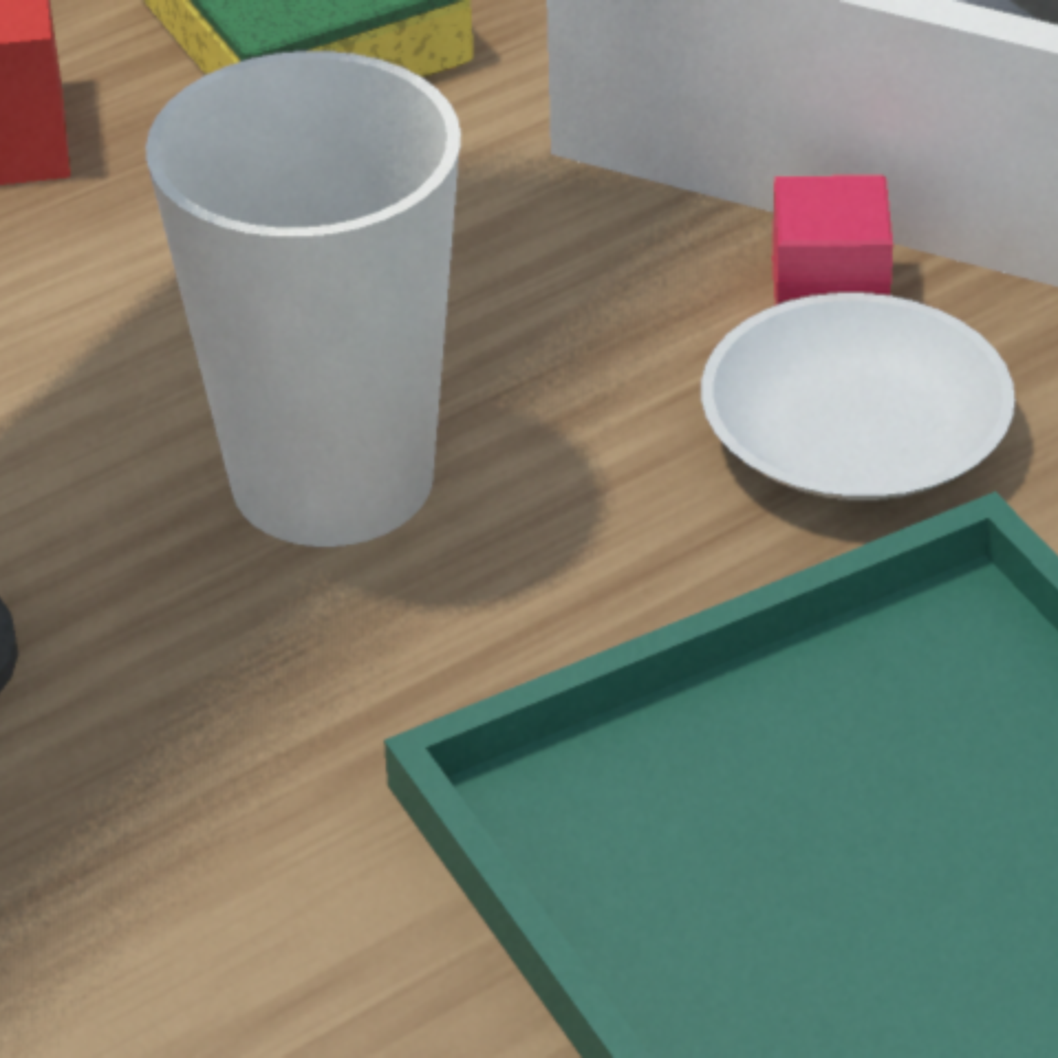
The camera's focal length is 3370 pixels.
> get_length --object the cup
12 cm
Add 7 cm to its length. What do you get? 19 cm
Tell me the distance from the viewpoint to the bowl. 87.9 cm
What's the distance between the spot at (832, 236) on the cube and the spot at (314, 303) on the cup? 16.7 cm
